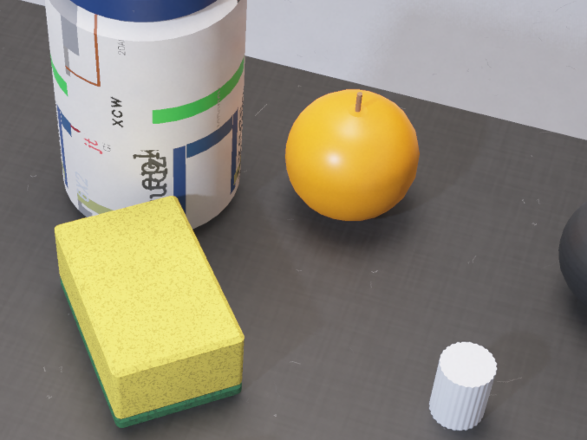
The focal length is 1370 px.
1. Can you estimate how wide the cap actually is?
22 millimeters
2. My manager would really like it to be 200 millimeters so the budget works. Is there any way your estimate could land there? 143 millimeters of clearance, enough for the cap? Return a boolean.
true
